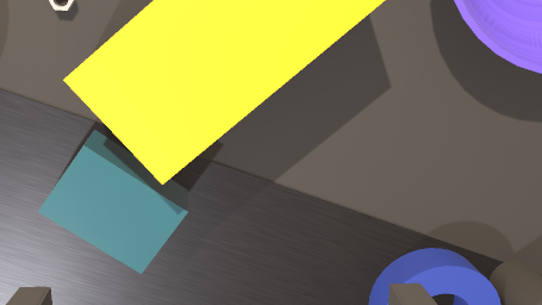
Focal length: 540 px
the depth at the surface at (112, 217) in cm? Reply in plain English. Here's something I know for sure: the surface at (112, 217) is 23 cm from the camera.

The camera is 23 cm from the surface at (112, 217).

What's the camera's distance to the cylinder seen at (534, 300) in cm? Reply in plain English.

The camera is 26.8 cm from the cylinder seen at (534, 300).

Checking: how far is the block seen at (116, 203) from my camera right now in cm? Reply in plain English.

Depth: 22.8 cm.

